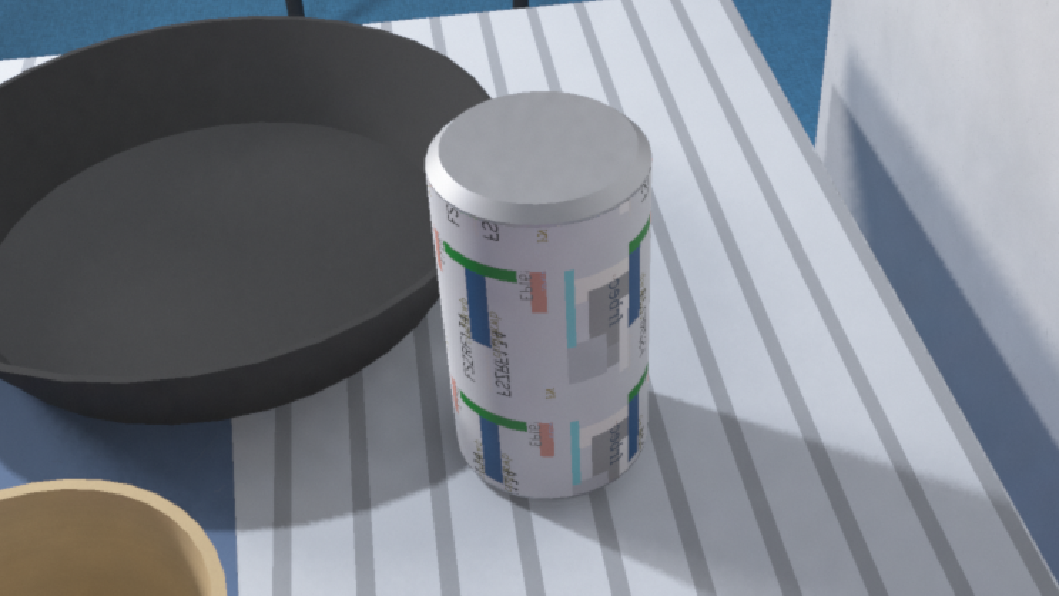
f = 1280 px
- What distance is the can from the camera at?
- 36.3 cm
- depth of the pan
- 54.4 cm
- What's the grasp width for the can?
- 6.3 cm
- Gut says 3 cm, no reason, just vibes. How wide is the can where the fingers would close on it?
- 6.3 cm
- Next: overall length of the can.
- 13.2 cm
